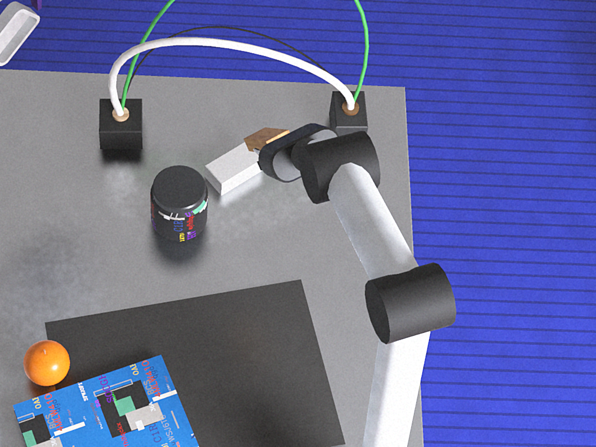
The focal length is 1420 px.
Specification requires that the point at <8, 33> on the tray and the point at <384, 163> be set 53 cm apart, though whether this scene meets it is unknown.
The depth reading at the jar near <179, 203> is 216 cm.
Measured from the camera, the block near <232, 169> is 227 cm away.
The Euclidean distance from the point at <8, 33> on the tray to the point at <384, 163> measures 66 cm.
